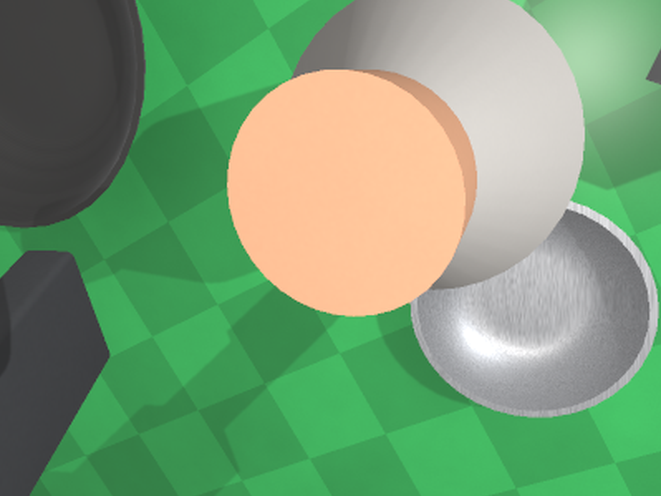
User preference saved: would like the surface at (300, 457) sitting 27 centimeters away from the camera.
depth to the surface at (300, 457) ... 30 centimeters
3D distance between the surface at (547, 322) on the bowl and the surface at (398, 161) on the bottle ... 19 centimeters
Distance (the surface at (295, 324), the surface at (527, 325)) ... 11 centimeters
